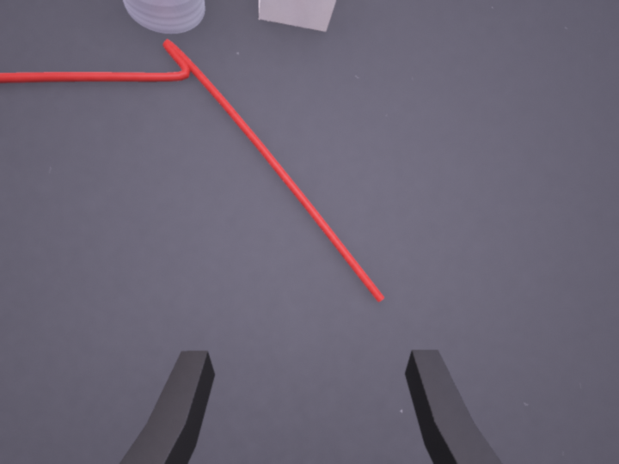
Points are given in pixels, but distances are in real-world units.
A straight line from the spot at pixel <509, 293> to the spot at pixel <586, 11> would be 31 centimetres long.
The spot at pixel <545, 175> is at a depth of 23.2 centimetres.
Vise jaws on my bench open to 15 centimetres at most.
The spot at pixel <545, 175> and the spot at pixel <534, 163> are 1.2 centimetres apart.
